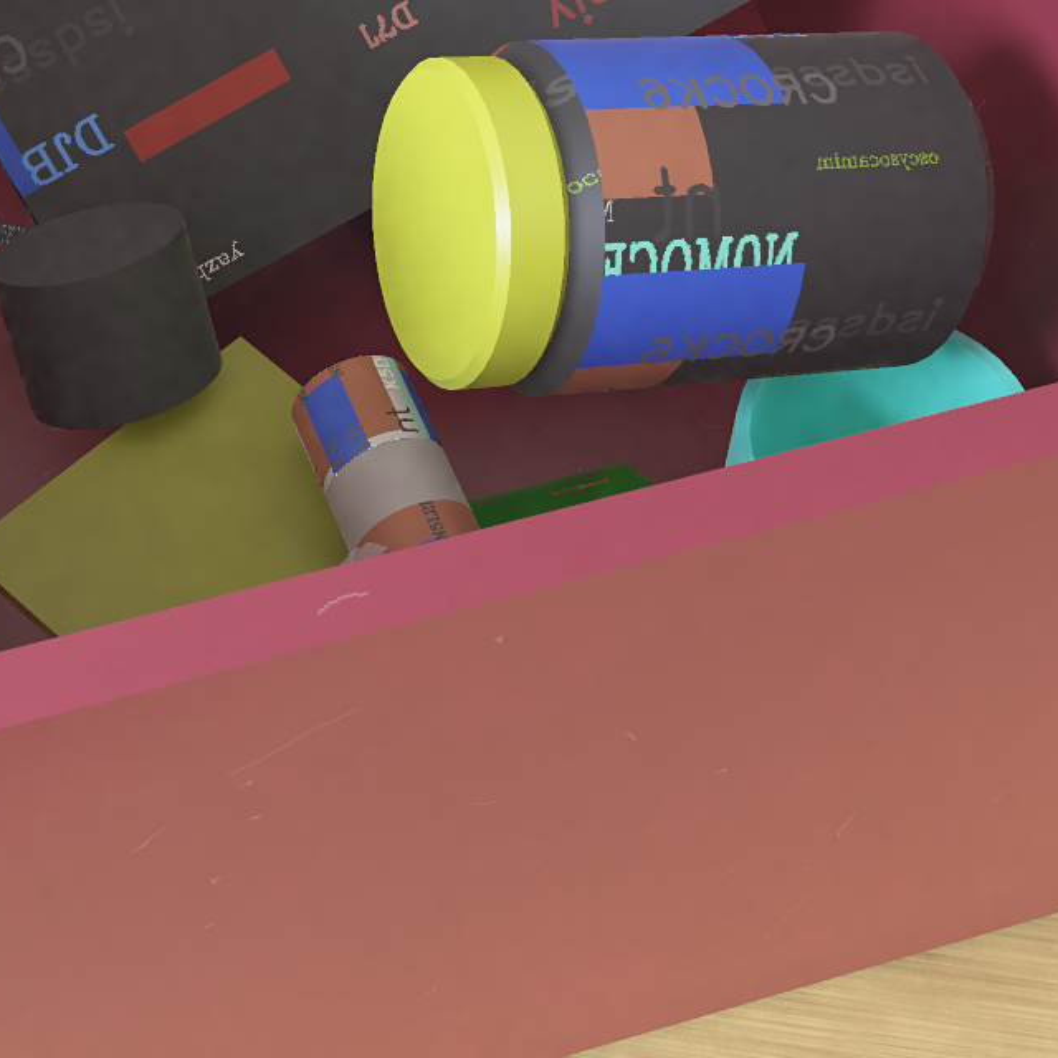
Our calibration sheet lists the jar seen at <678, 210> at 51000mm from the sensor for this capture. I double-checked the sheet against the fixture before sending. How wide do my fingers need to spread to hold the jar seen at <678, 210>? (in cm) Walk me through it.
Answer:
51000mm can't be right, so I'll go by the picture.
Distance ≈ 51.5 cm
Edge pixels: (679, 36), (688, 383)
Apparent size = √((688 − 679)² + (383 − 36)²) = 347 px
Focal length ≈ 2610 px
True size = distance × apparent size ÷ focal length = 51.5 × 347 ÷ 2610 = 6.8 cm
